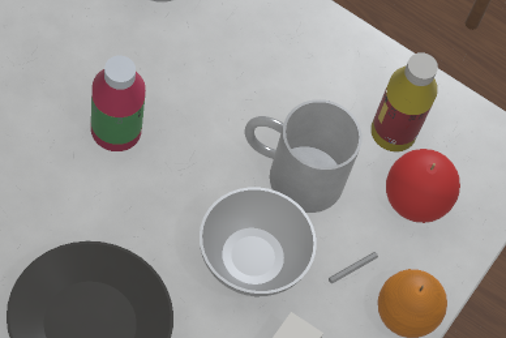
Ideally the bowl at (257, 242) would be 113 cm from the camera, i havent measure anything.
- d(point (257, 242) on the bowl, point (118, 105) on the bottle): 20 cm.
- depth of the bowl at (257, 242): 133 cm.
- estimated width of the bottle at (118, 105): 5 cm.
